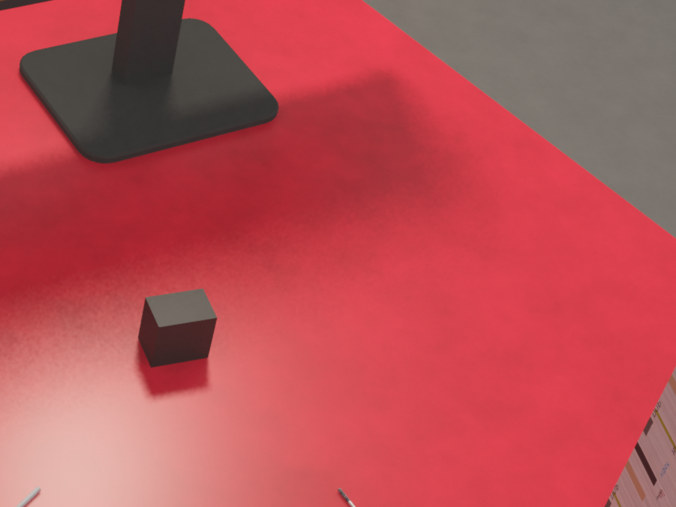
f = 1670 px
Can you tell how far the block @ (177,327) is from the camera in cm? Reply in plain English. The block @ (177,327) sits 137 centimetres from the camera.
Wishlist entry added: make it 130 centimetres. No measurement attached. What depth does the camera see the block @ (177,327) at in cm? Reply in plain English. The depth of the block @ (177,327) is 137 centimetres.
